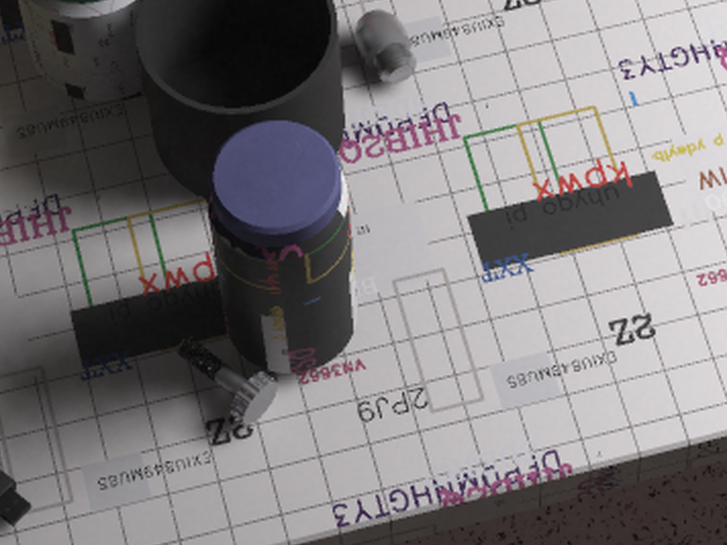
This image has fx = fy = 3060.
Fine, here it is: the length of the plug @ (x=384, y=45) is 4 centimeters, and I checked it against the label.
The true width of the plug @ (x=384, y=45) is 3 centimeters.
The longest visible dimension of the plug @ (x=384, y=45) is 4 centimeters.
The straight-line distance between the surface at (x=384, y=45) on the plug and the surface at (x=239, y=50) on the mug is 8 centimeters.
